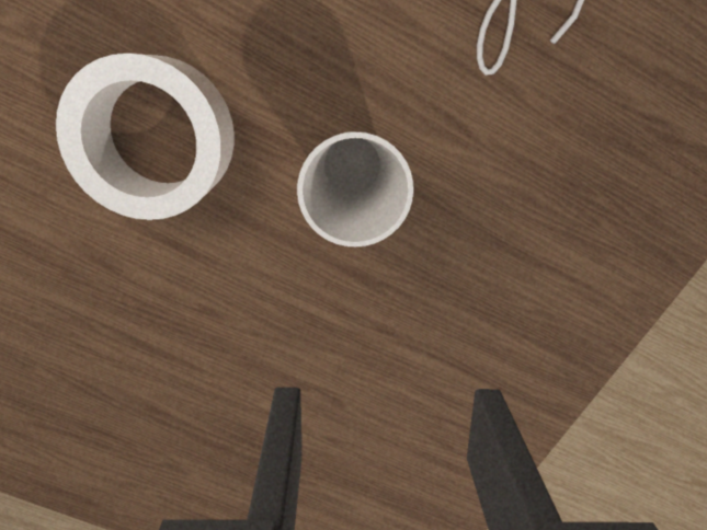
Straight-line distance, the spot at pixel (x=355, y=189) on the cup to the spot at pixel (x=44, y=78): 23.8 centimeters.
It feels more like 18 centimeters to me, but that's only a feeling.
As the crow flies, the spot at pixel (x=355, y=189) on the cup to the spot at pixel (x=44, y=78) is 23.8 centimeters.
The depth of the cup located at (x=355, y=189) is 41.1 centimeters.
